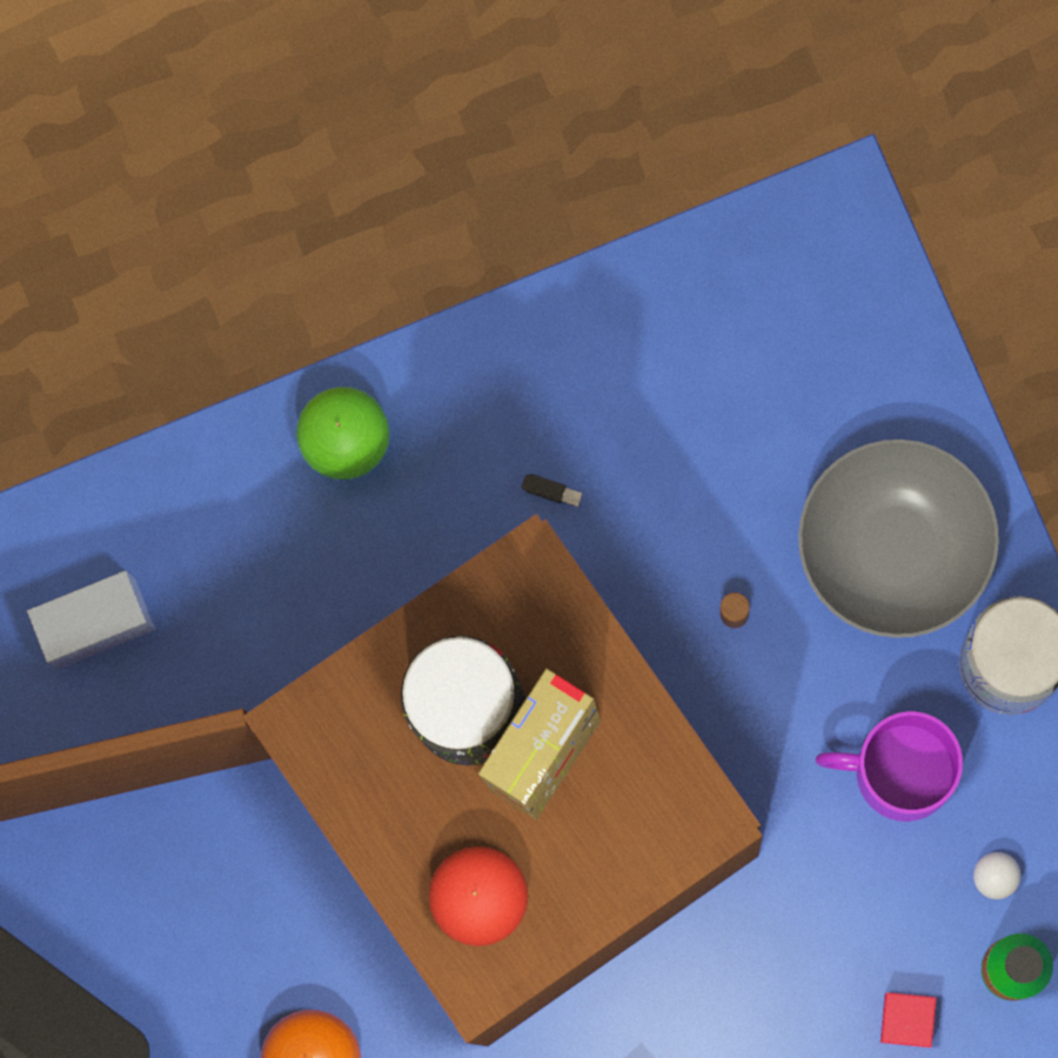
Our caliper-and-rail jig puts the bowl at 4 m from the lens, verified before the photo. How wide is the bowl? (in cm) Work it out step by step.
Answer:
Distance ≈ 400.0 cm (given)
Edges: (798, 538), (997, 538)
Apparent size = 997 - 798 = 199 px
Focal length ≈ 3800 px
Real size = distance · apparent size / focal length = 400.0 · 199 / 3800 = 20.9 cm
